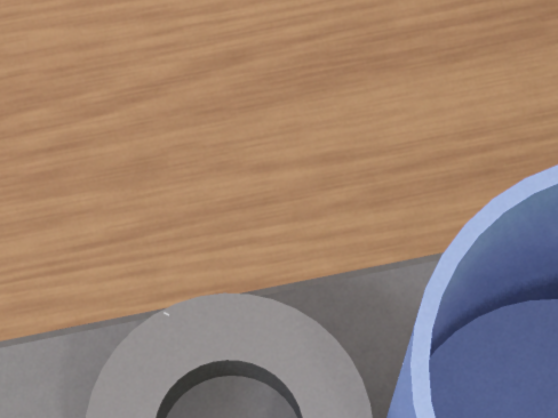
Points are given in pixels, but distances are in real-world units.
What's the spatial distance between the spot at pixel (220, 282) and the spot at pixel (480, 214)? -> 91.1 cm
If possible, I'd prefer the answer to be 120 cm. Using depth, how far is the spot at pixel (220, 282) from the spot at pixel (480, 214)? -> 91.1 cm
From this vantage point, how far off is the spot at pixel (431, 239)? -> 124.3 cm
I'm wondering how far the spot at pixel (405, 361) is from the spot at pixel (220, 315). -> 7.5 cm
